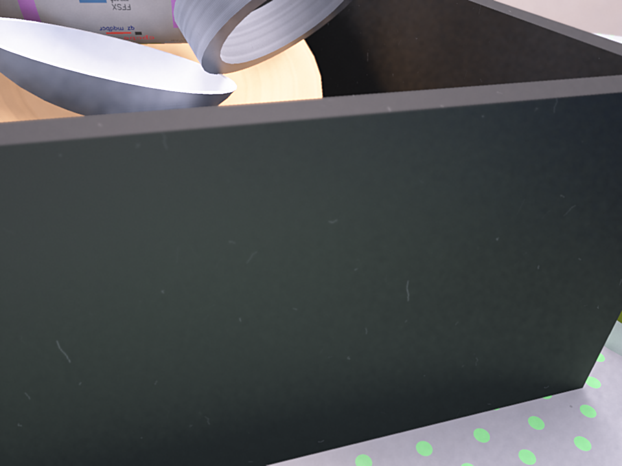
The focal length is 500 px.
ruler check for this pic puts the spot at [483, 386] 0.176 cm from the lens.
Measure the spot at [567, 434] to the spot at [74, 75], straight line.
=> Approximately 0.216 m.
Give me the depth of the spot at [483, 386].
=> 0.176 cm can't be right. It looks like about 0.176 m.
